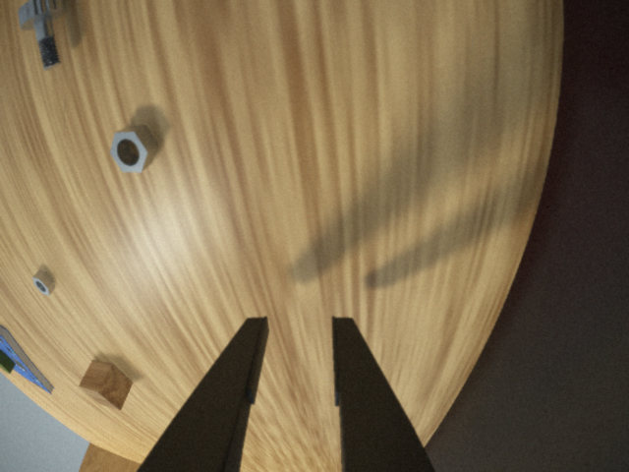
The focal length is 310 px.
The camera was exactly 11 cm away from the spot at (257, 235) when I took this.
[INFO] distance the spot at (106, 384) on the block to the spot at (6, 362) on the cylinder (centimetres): 28
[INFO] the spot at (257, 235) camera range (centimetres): 11
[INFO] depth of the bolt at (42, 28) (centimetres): 6
